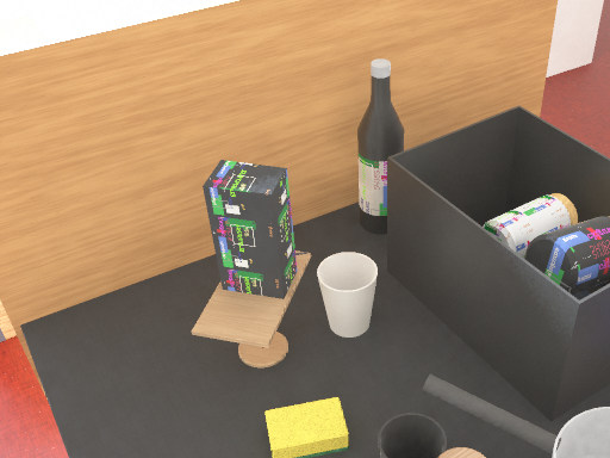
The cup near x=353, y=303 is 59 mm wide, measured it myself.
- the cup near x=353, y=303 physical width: 59 mm
